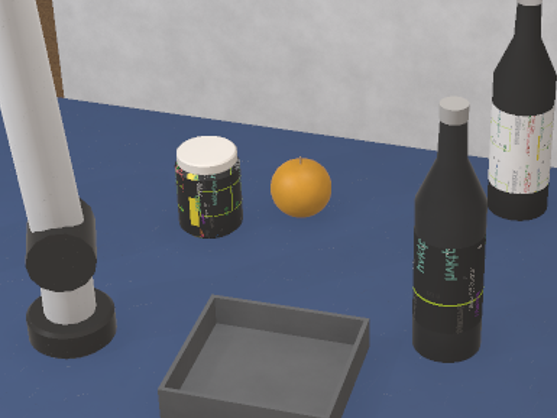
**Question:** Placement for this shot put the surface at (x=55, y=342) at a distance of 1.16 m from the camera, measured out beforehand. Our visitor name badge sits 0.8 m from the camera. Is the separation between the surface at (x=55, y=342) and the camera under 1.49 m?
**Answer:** yes

